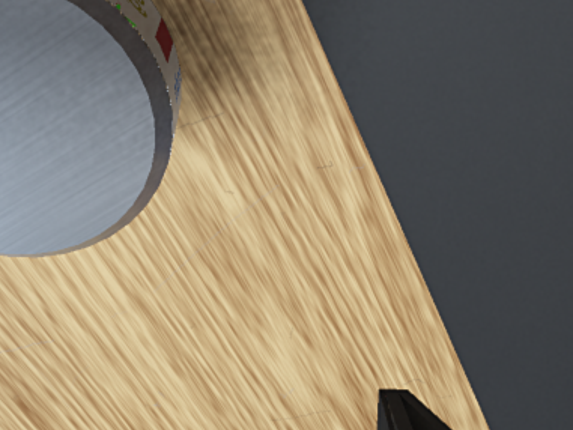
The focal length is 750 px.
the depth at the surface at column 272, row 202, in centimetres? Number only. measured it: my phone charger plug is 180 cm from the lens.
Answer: 24.2
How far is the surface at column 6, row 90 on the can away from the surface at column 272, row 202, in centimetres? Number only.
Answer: 9.2
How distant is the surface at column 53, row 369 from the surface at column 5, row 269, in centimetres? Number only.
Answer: 4.6
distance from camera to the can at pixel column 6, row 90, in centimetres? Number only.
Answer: 18.1
